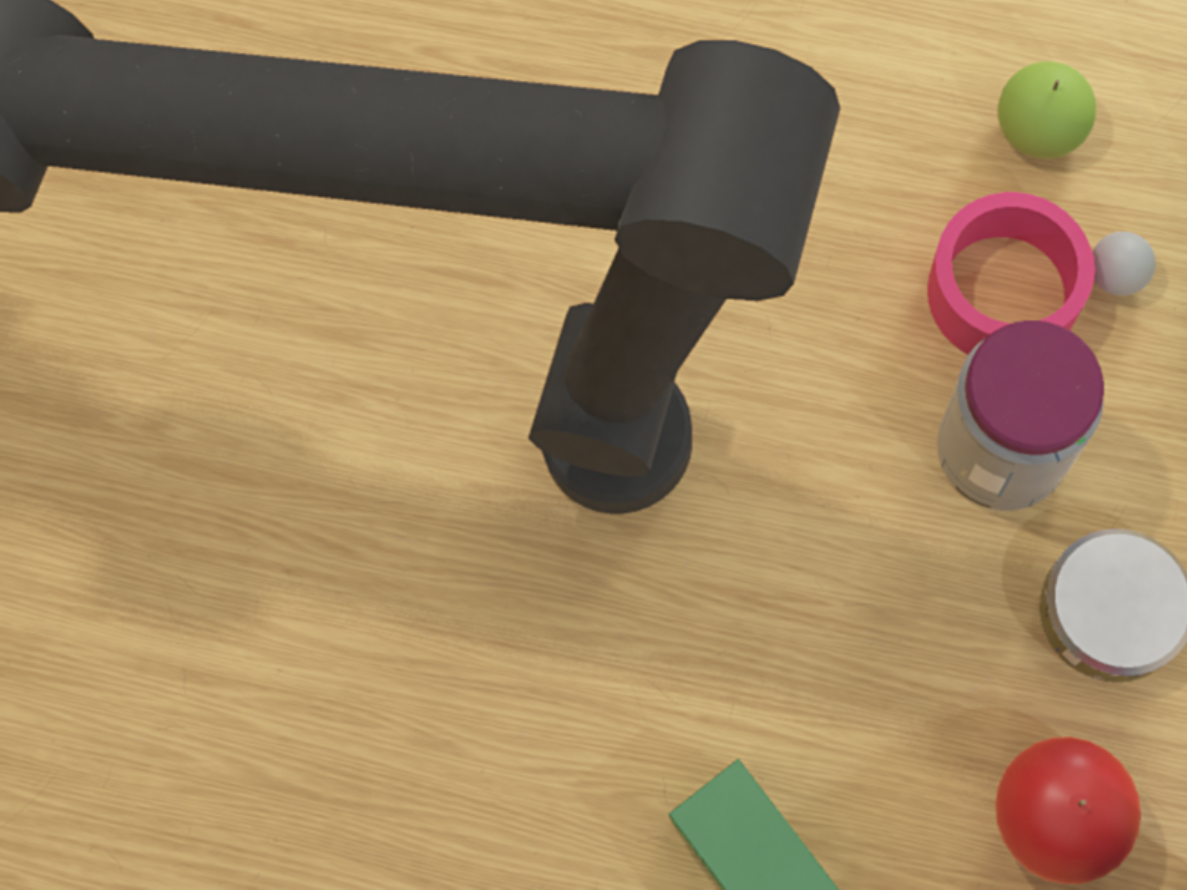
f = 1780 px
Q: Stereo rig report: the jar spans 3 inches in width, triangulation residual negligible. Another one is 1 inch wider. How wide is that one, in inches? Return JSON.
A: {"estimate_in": 4}
